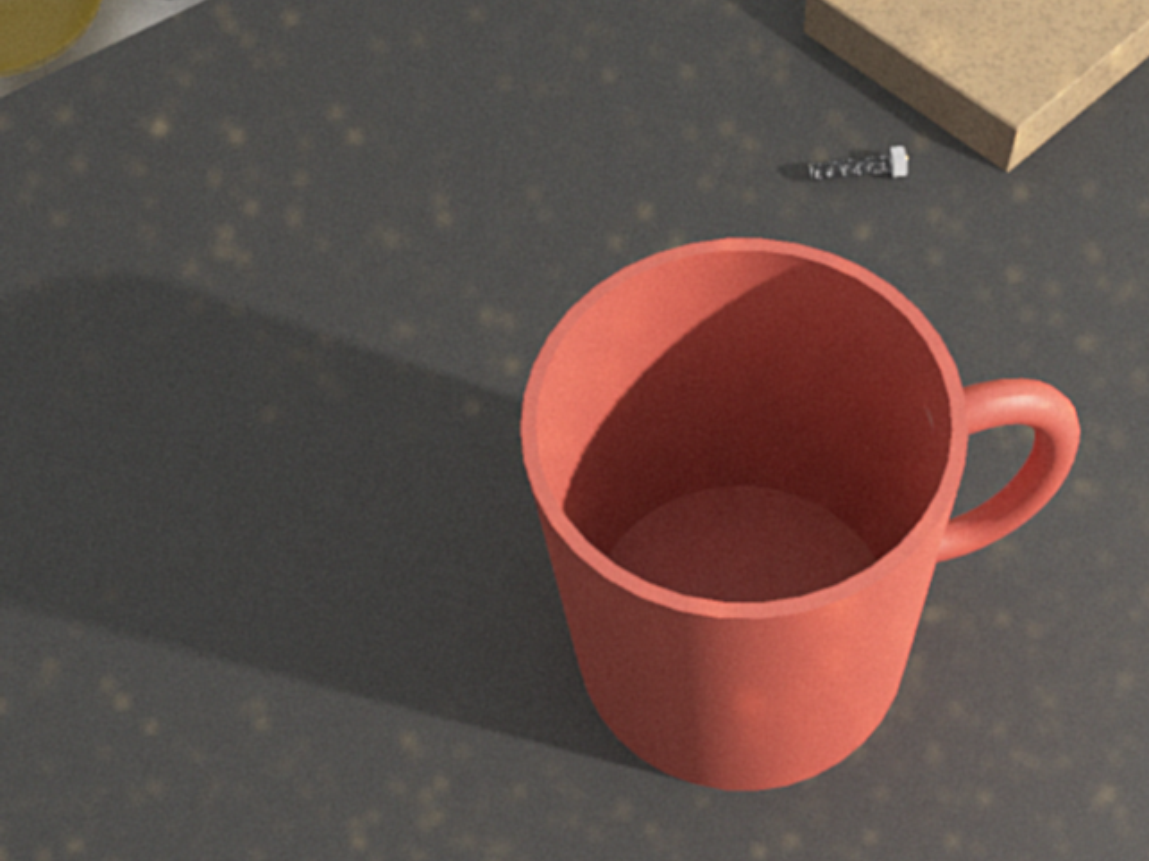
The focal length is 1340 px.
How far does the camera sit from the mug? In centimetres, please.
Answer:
38.2 cm
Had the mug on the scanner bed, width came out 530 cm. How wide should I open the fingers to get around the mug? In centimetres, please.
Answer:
It looks closer to 10.1 cm, so I'd double-check that 530 cm.
